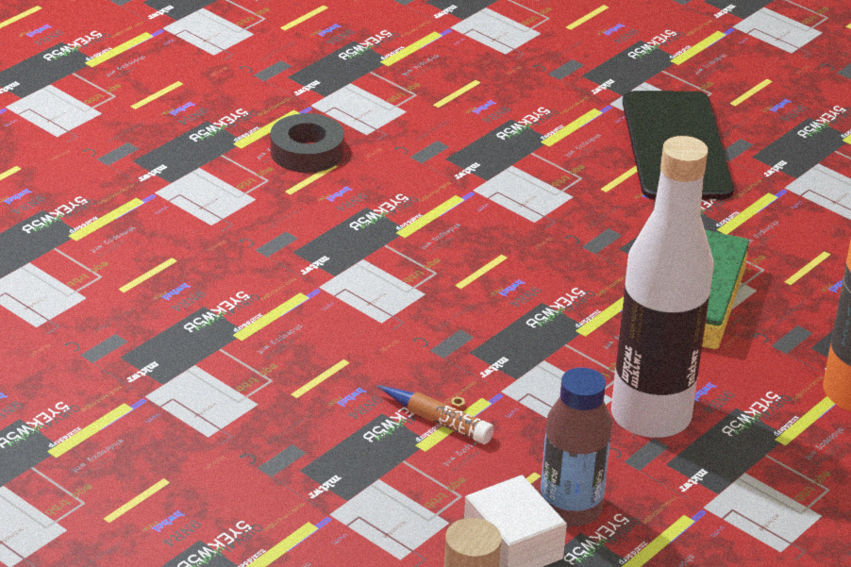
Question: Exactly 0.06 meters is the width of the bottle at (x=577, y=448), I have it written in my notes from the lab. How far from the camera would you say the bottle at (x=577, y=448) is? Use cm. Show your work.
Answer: True span = 6.0 cm (from the question)
Edge pixels: (544, 443), (609, 450)
Span in pixels = √((609 - 544)² + (450 - 443)²) = 65 px
Focal length ≈ 2260 px
Distance = focal length × true span / span in pixels = 2260 × 6.0 / 65 = 208.6 cm
